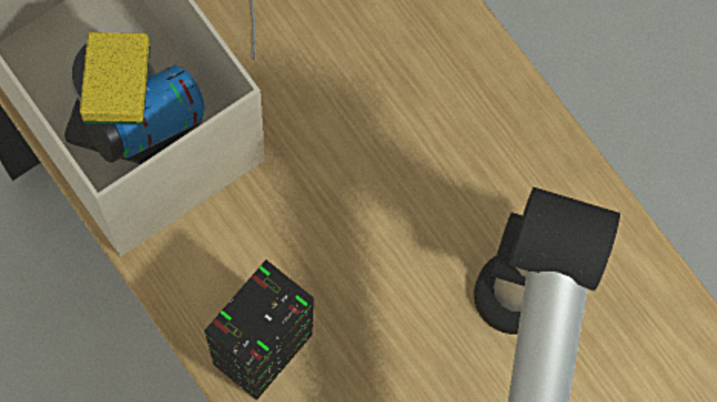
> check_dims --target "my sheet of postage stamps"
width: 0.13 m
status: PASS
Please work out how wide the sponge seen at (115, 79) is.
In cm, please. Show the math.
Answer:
Distance ≈ 167.2 cm
Opposite edges: (83, 76), (147, 81)
Apparent size = √((147 − 83)² + (81 − 76)²) = 64 px
Focal length ≈ 1600 px
Real size = distance × apparent size ÷ focal length = 167.2 × 64 ÷ 1600 = 6.7 cm
